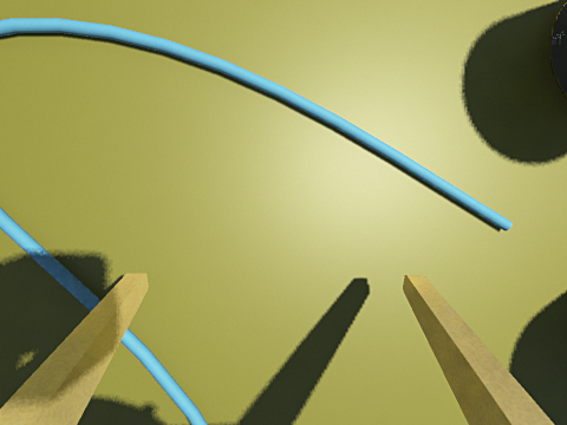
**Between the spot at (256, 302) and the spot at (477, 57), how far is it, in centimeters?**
14.8

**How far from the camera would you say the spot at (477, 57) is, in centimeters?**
15.6

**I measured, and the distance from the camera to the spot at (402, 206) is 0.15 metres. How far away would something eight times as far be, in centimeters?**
120

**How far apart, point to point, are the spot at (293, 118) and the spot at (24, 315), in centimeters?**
12.9

